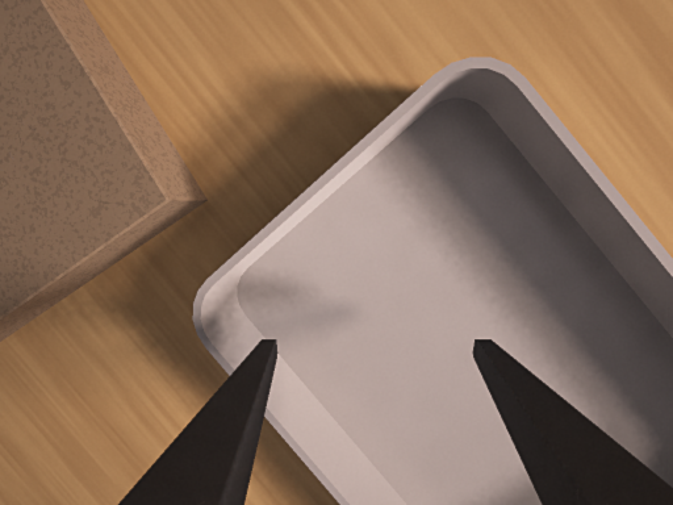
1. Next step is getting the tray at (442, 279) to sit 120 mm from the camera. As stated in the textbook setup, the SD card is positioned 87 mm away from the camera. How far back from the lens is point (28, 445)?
About 183 mm.
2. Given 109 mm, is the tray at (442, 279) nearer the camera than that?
No
